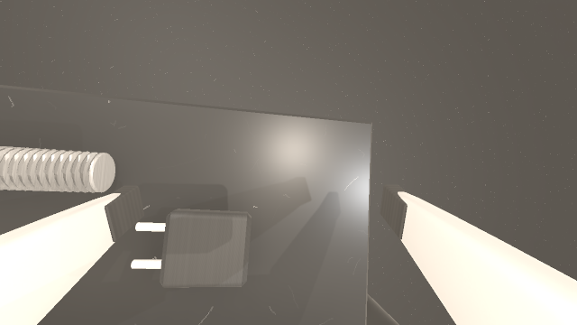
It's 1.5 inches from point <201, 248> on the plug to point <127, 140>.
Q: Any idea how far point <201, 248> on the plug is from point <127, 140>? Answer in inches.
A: 1.5 inches.
